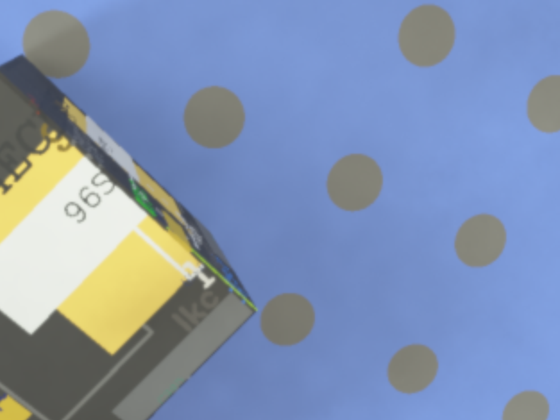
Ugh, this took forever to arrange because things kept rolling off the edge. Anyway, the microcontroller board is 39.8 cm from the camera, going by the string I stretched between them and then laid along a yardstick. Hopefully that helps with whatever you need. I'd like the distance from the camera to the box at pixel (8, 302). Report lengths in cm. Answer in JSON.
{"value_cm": 14.4}
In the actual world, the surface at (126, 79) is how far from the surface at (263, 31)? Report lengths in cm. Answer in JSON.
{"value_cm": 3.6}
